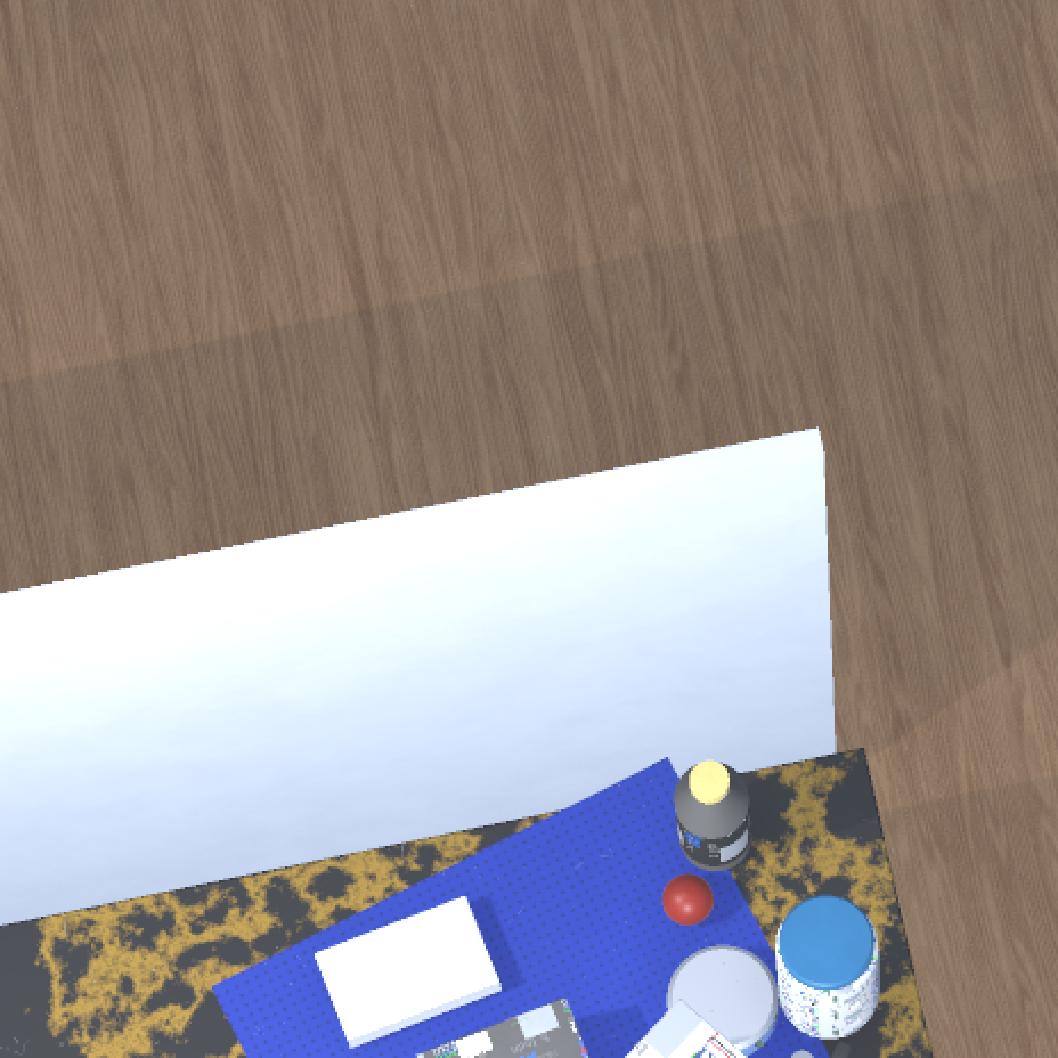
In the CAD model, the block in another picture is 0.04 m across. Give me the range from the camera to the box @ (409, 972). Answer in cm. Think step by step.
True span ≈ 7.8 cm
Endpoints: (390, 924), (426, 1017)
Span in the image = sqrt((426 - 390)^2 + (1017 - 924)^2) = 100 px
Focal length ≈ 5980 px
Distance = focal length * true span / span in the image = 5980 * 7.8 / 100 = 466.4 cm
